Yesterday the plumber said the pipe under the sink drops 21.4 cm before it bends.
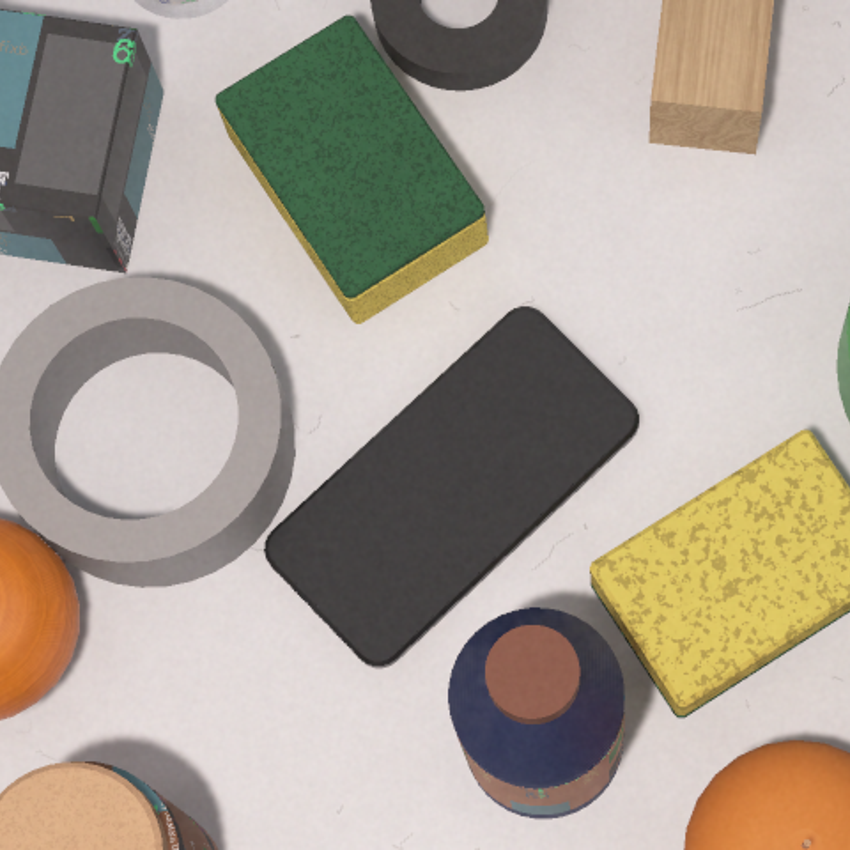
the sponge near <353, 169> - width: 6.5 cm.
